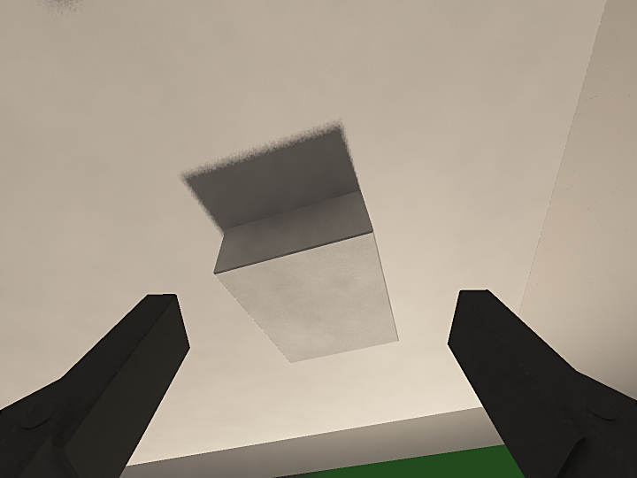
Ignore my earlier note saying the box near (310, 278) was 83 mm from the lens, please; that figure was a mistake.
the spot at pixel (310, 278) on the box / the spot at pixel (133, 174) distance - 110 mm.
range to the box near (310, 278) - 157 mm.
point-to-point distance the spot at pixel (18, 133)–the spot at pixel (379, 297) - 202 mm.
